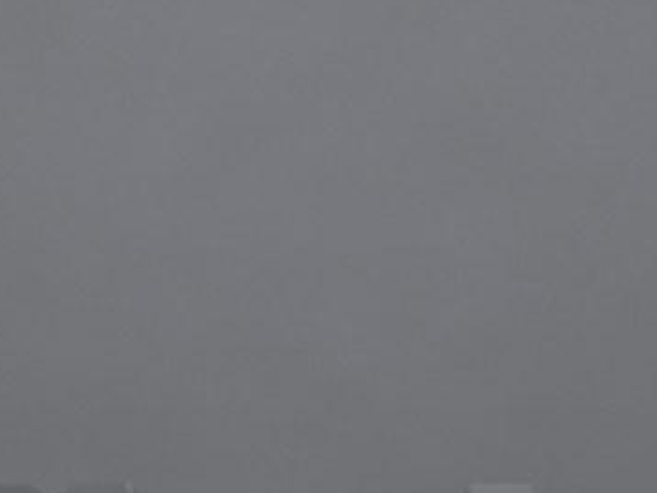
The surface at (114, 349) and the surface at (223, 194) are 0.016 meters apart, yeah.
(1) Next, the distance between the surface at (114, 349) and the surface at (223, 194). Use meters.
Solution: Straight line: 0.016 meters.
